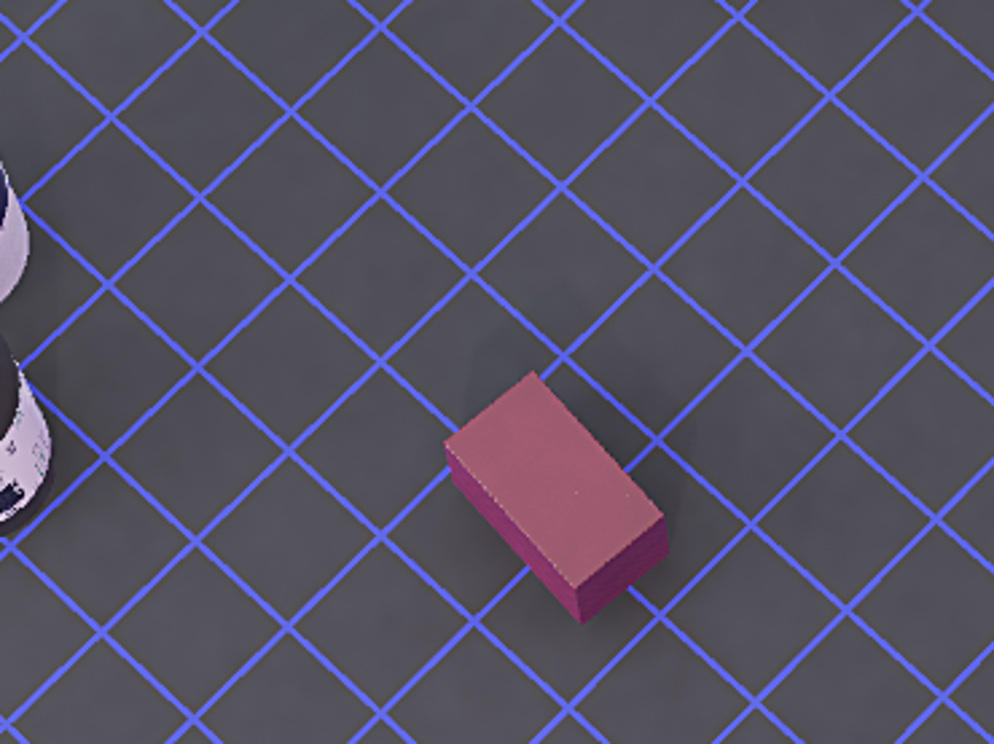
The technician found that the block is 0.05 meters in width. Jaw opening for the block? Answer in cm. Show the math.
Actual size ≈ 5.0 cm (given)
There's nothing to calculate: the width is 5.0 cm.
